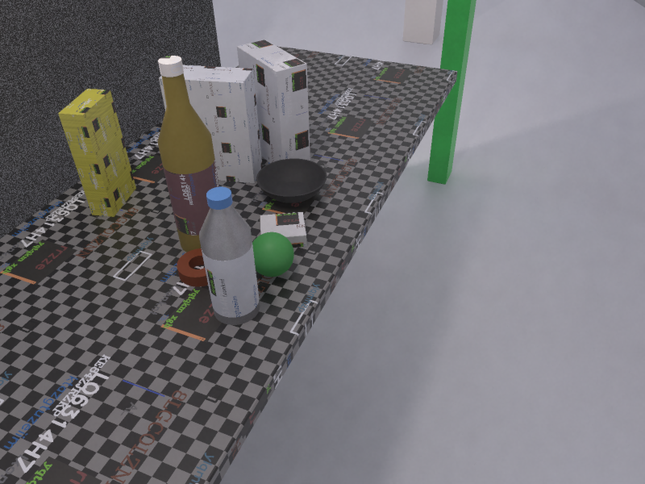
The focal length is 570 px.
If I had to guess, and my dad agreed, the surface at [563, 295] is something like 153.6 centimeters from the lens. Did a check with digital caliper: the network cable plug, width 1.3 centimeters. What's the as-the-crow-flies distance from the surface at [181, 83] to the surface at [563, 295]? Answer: 144.1 centimeters
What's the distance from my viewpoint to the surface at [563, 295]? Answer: 178.2 centimeters
